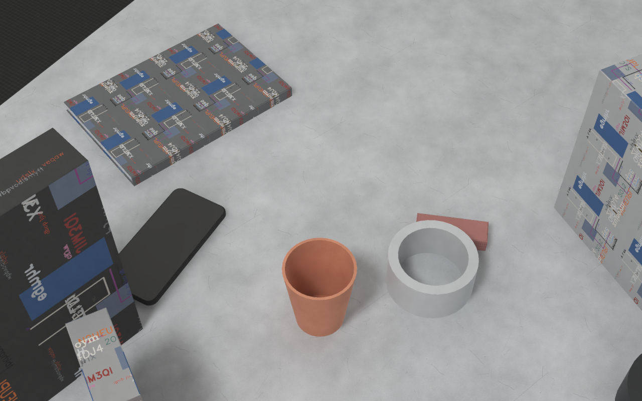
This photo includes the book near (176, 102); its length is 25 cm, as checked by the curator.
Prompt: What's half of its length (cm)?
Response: Going by the figure you gave, it's 12.5 cm.

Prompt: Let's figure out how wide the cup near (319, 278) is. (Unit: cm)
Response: 7.2 cm wide.

